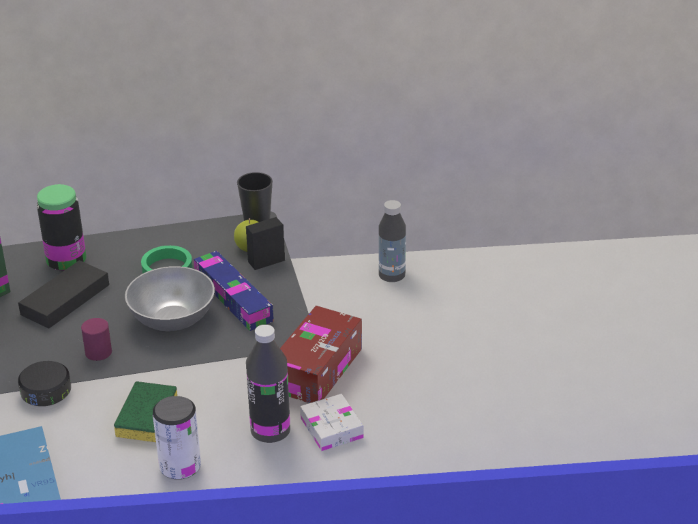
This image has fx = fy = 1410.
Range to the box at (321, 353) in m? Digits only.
2.35
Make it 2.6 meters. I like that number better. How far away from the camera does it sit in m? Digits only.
2.35
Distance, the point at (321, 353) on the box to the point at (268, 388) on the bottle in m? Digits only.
0.17
